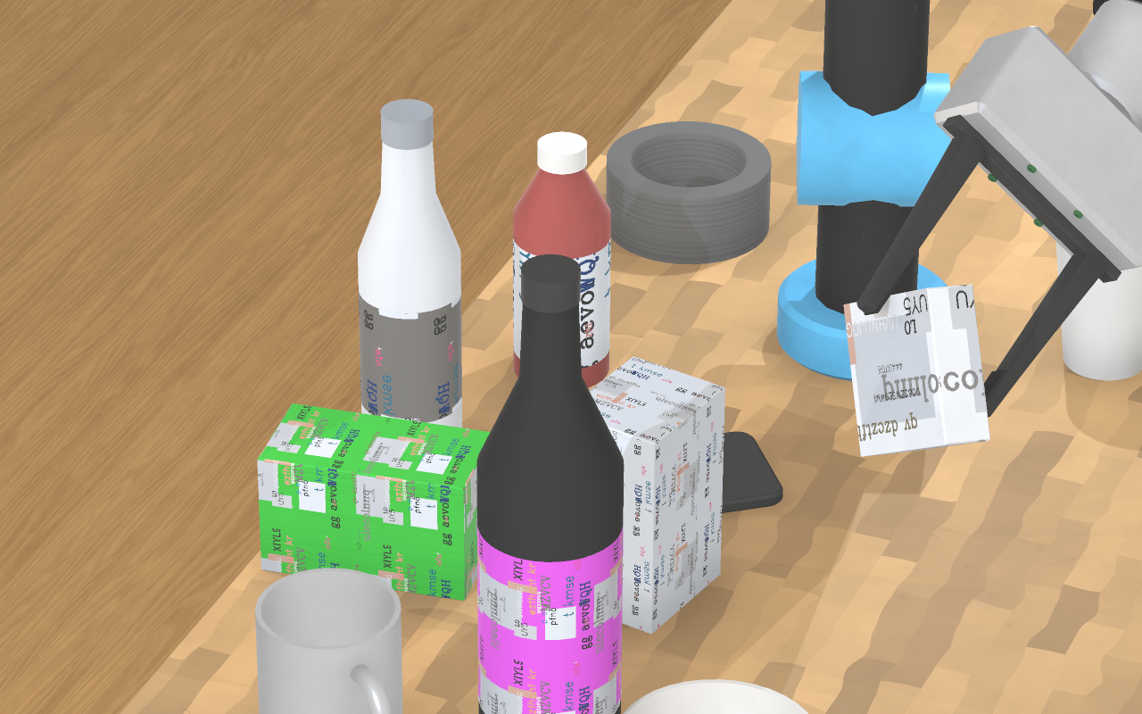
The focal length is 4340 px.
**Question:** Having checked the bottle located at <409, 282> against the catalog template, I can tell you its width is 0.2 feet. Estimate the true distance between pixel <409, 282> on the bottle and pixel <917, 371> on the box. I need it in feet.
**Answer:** Straight line: 1.7 feet.

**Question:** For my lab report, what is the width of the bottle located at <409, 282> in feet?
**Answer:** Using the given value, 0.2 feet.

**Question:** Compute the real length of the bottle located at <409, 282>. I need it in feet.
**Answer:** It's 0.7 feet long.

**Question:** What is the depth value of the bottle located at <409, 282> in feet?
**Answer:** 8.5 feet from the camera.

